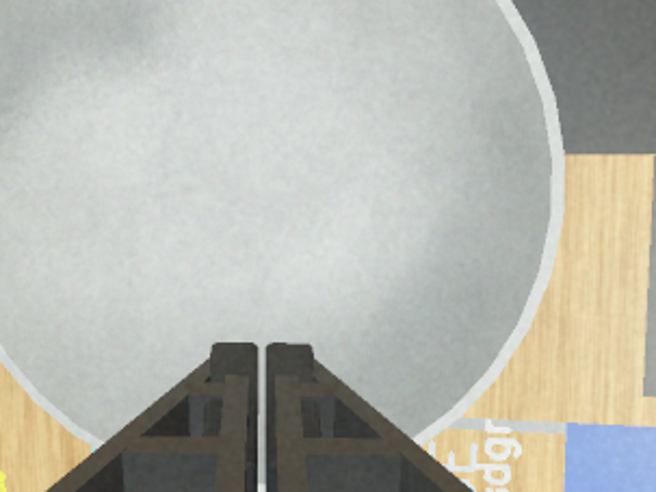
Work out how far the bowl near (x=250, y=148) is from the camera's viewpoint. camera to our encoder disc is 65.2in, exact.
10.9in
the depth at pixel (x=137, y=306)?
11in
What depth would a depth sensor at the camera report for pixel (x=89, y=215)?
10.9in
